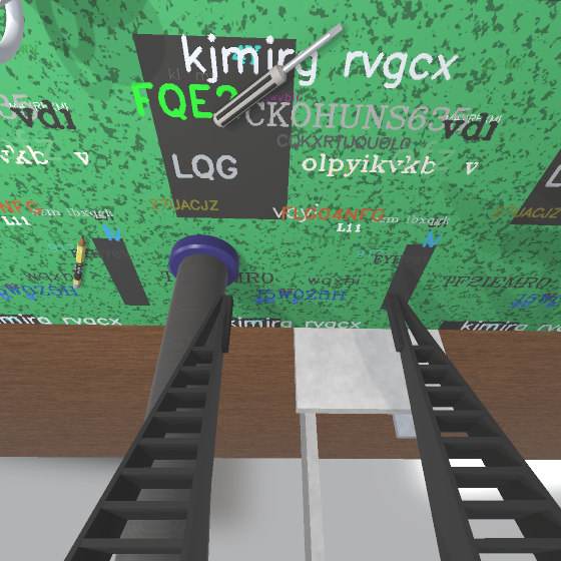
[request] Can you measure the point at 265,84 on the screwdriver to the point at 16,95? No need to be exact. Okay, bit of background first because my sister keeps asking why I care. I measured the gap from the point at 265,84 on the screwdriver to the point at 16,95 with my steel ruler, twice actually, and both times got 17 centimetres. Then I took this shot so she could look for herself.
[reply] 17 centimetres
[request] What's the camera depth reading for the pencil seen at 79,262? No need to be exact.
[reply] 37 centimetres
